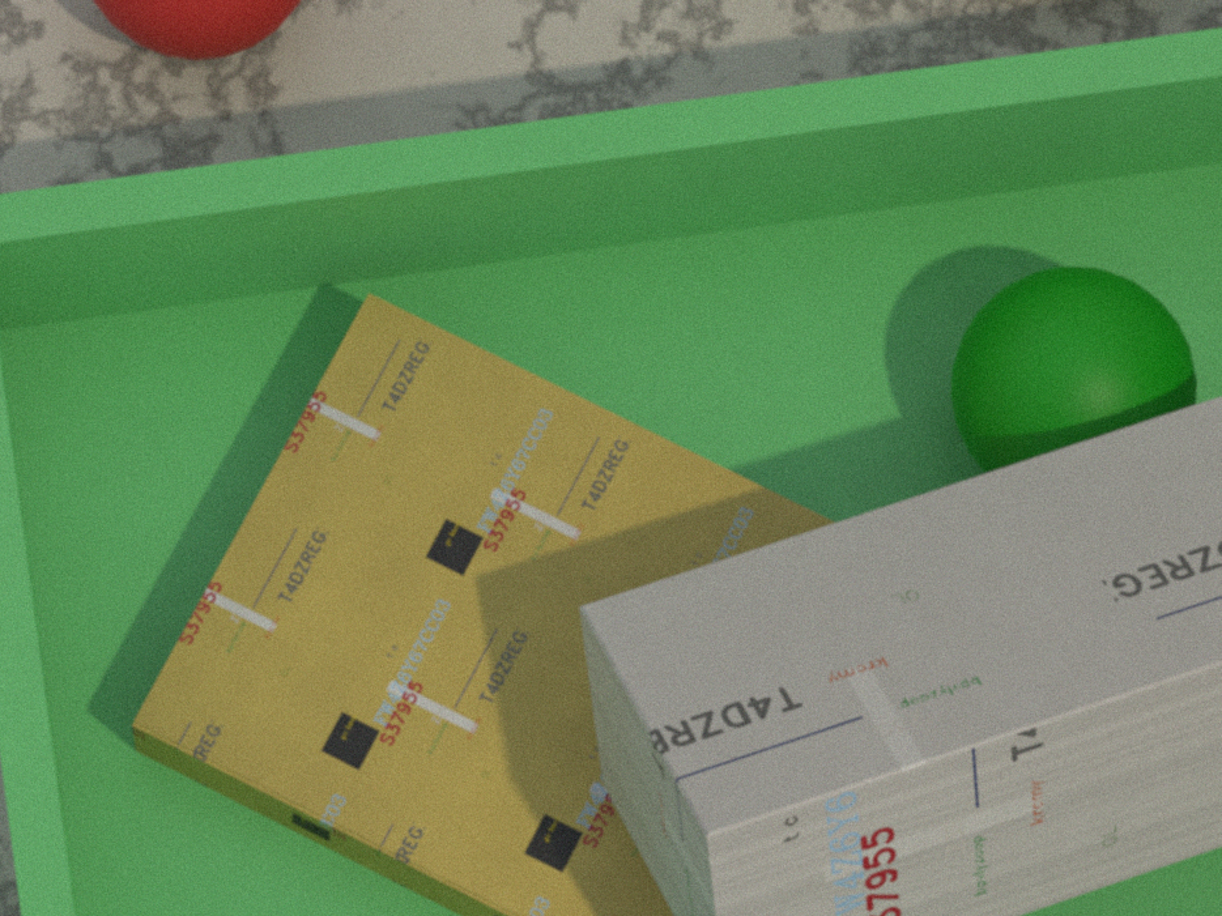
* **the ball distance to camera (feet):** 5.1
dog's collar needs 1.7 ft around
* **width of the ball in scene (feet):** 0.2
